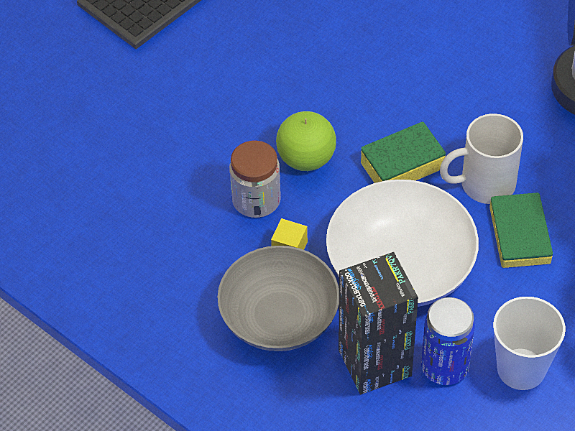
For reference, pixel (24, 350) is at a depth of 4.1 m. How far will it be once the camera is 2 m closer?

That would be 2.1 m.

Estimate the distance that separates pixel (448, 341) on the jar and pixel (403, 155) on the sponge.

It comes to 0.45 m.

